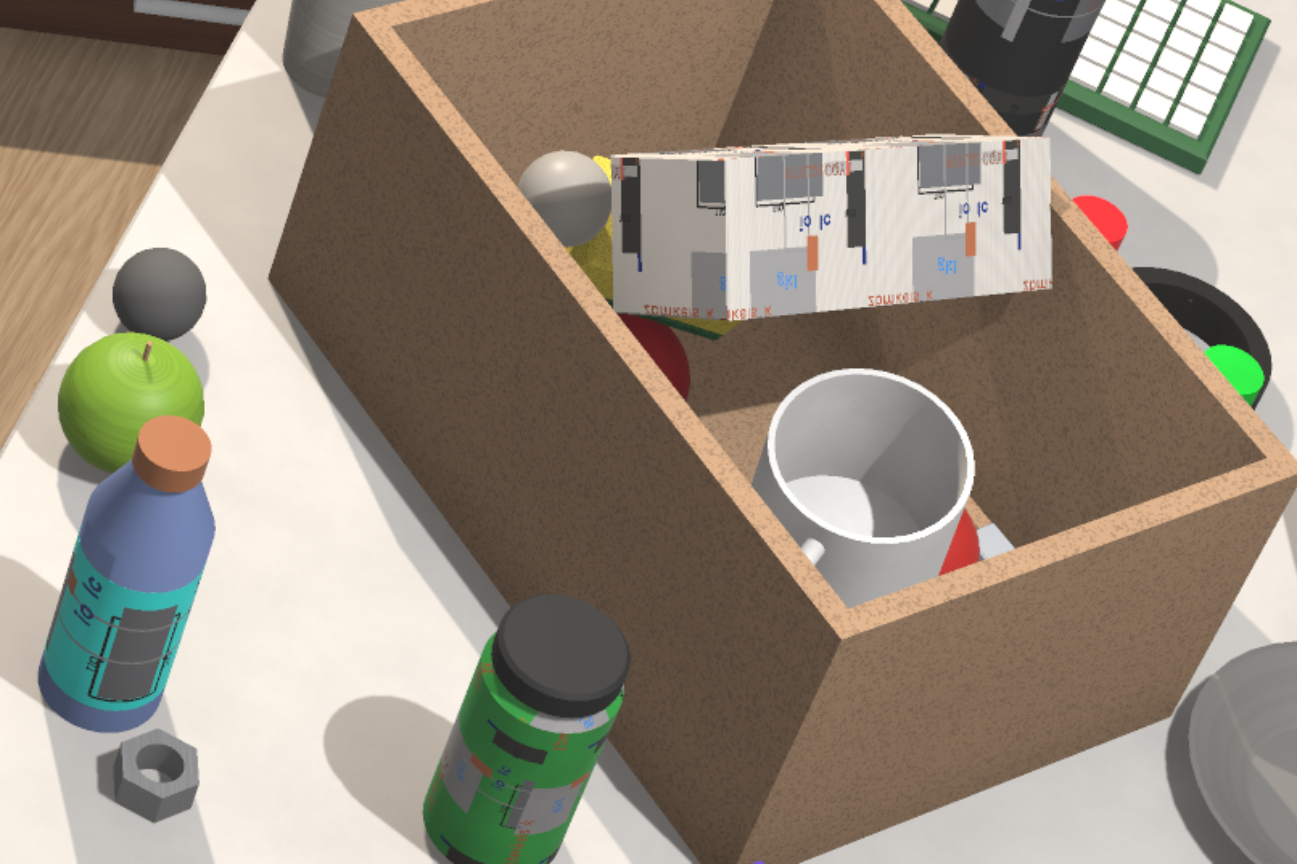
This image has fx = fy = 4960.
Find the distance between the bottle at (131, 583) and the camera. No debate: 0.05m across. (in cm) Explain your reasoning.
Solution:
Physical size = 5.0 cm, as given
Opposite edges: (73, 554), (194, 592)
Size in pixels = √((194 − 73)² + (592 − 554)²) = 127 px
Distance from the camera = focal length × physical size ÷ size in pixels = 4960 × 5.0 ÷ 127 = 195.3 cm
